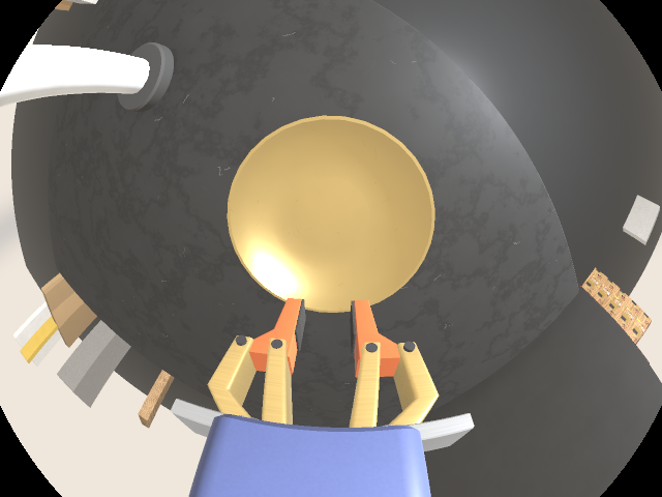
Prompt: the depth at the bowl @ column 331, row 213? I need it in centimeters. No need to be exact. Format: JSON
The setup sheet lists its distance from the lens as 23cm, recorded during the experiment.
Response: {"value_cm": 23}

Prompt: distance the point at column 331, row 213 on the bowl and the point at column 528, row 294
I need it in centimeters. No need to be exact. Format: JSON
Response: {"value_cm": 35}

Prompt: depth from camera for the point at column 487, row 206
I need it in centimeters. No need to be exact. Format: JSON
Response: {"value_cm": 22}

